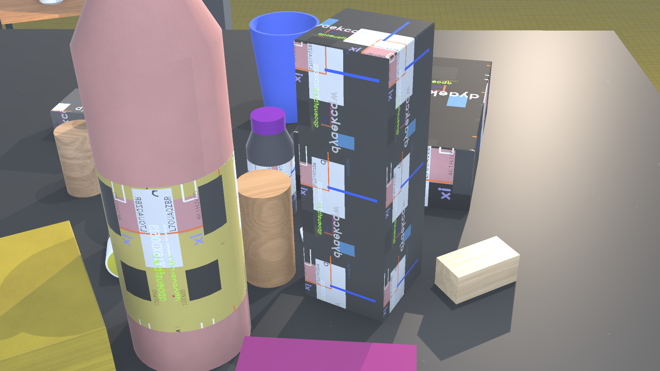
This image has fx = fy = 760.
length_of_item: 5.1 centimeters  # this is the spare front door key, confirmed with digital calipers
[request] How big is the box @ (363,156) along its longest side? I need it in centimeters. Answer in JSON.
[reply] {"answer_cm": 22.4}
